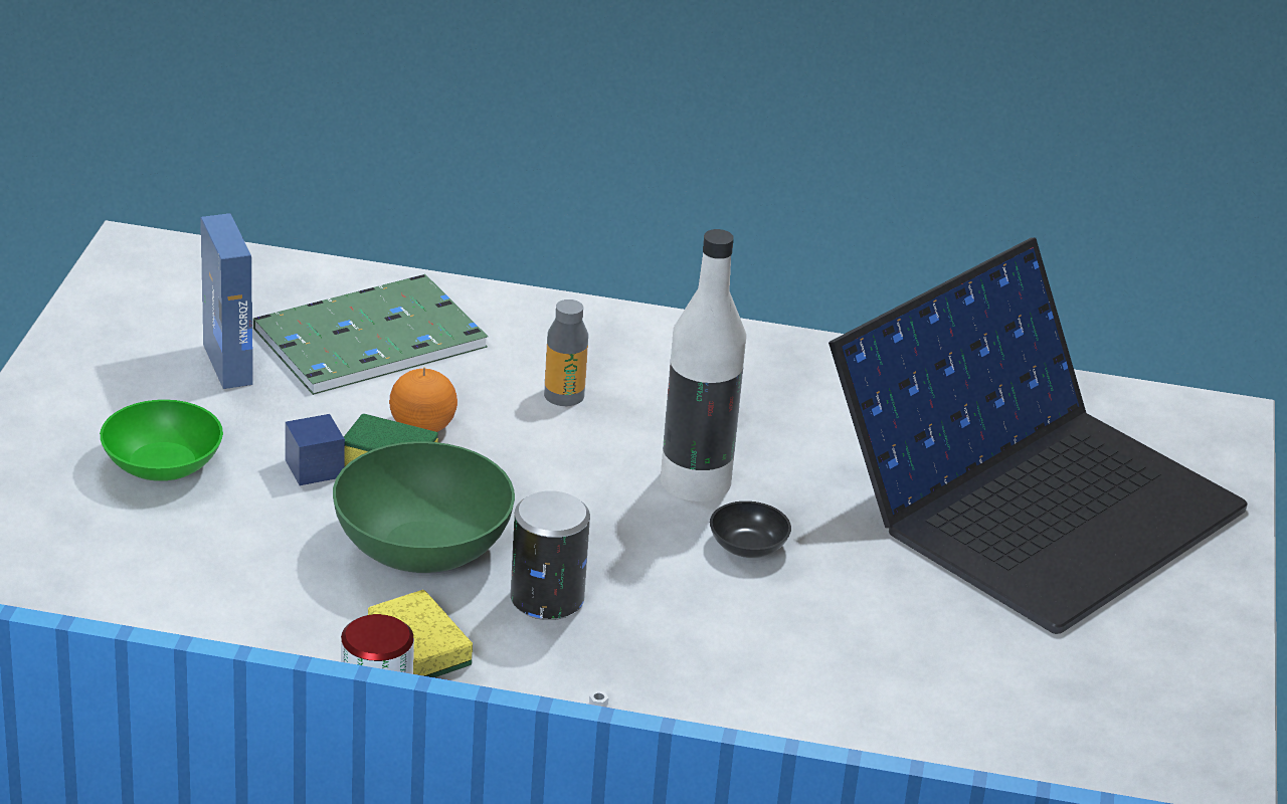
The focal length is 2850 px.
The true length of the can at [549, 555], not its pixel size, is 0.13 metres.
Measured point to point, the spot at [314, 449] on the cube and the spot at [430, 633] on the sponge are 0.31 metres apart.
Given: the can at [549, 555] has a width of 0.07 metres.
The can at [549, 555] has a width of 0.07 metres.
